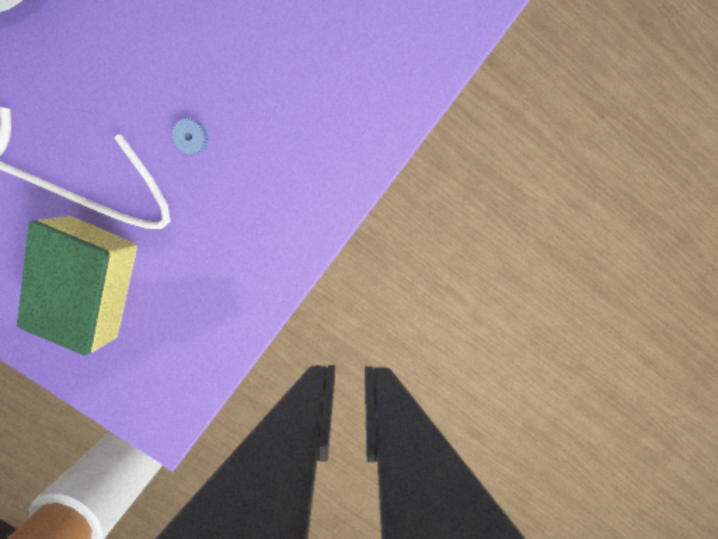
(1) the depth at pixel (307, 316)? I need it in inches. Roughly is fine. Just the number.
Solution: 50
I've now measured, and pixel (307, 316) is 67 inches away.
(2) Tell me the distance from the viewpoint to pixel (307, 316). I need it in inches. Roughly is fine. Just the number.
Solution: 67
